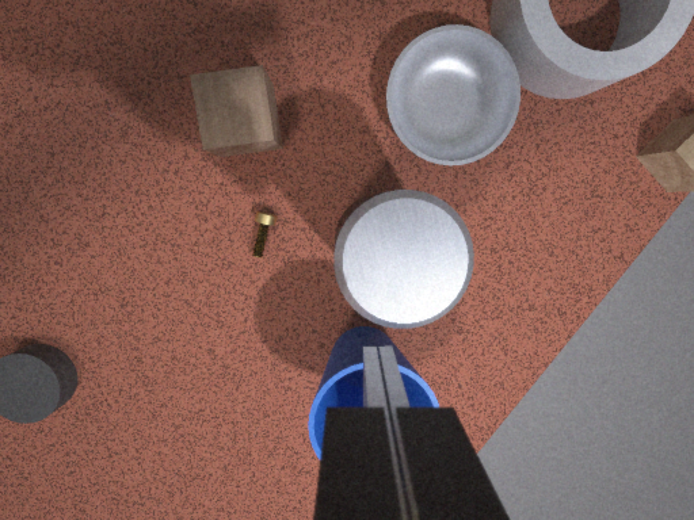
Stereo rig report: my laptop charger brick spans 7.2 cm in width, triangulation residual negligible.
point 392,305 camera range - 19.6 cm
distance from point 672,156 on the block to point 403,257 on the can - 22 cm
